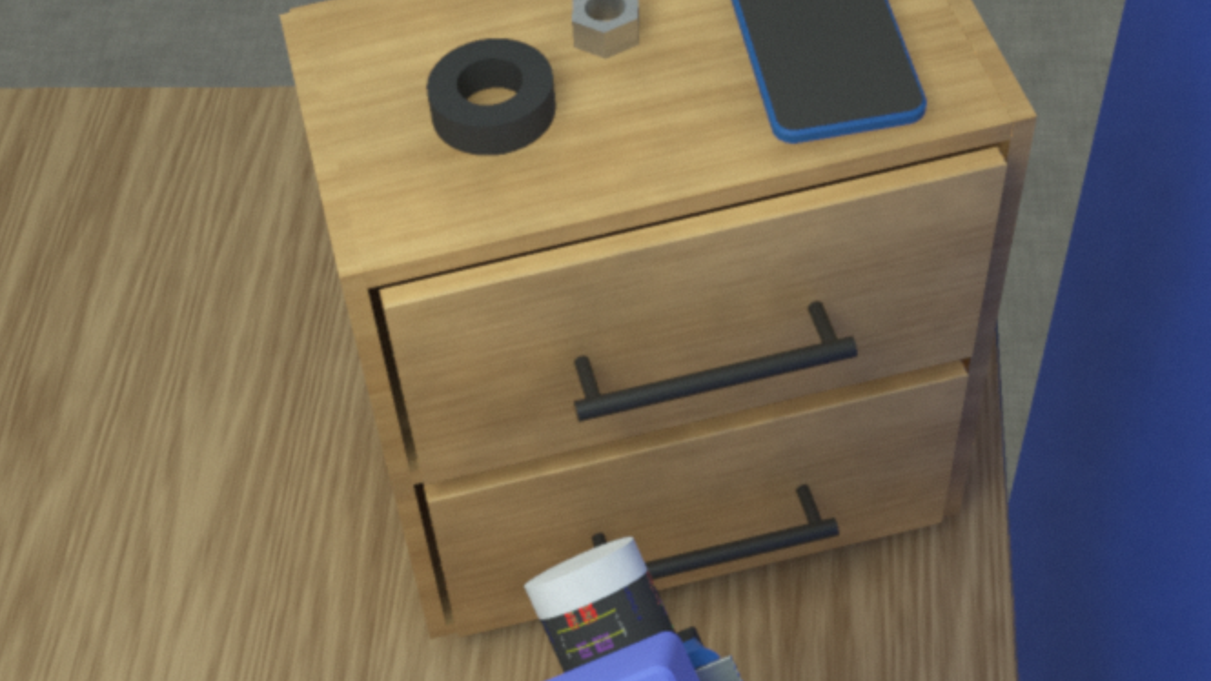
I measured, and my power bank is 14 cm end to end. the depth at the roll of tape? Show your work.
True size ≈ 5.9 cm
Opposite edges: (431, 107), (553, 86)
Size in the image = √((553 - 431)² + (107 - 86)²) = 124 px
Focal length ≈ 1830 px
Distance = focal length · true size / size in the image = 1830 · 5.9 / 124 = 87.1 cm
